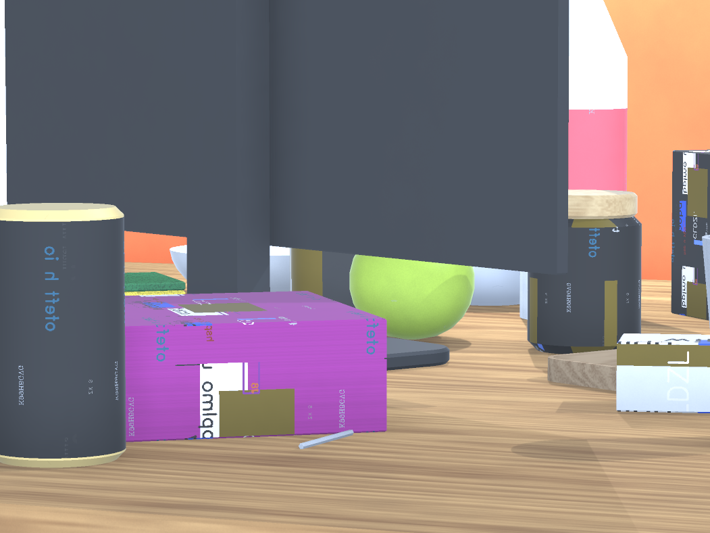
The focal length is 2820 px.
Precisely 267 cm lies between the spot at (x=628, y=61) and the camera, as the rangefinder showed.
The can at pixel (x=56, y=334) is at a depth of 152 cm.
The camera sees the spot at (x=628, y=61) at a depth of 267 cm.
